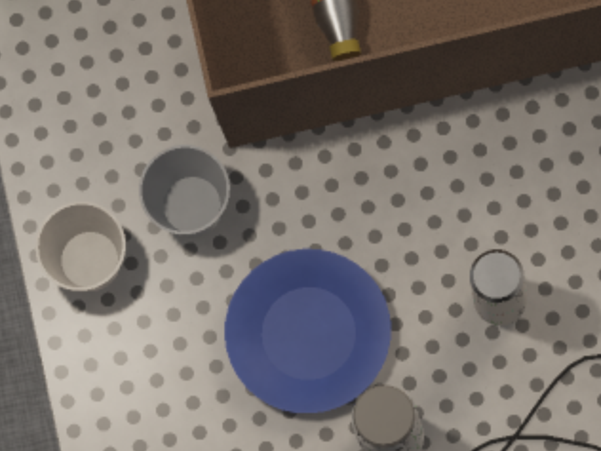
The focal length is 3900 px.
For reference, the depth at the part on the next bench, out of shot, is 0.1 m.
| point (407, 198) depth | 3.9 m |
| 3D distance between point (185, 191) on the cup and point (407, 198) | 0.2 m |
